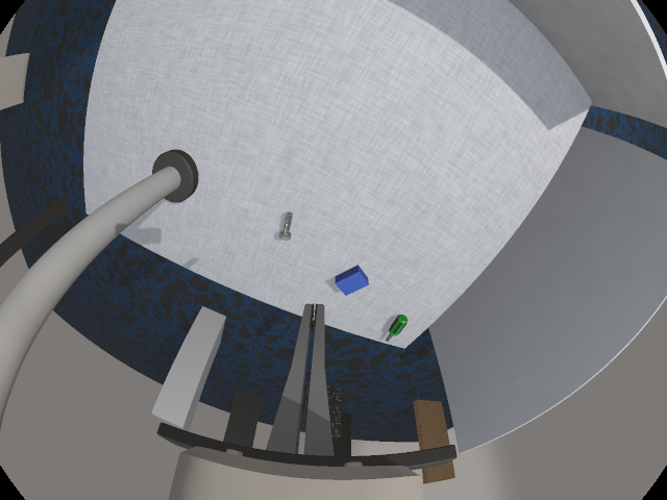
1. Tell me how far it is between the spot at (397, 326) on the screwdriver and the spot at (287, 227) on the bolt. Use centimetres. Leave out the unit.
30.4
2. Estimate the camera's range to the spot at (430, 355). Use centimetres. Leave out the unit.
214.1
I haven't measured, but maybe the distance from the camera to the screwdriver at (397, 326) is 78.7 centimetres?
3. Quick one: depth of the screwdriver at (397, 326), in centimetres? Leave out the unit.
48.9
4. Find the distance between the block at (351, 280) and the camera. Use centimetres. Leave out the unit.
42.6
